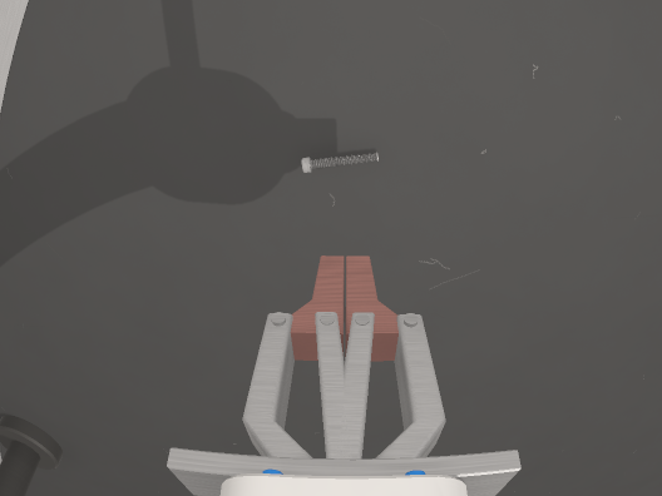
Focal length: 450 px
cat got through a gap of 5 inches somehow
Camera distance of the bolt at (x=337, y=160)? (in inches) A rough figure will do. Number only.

9

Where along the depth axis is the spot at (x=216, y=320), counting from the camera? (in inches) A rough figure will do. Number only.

12

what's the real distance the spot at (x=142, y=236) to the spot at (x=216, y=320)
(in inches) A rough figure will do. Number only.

3

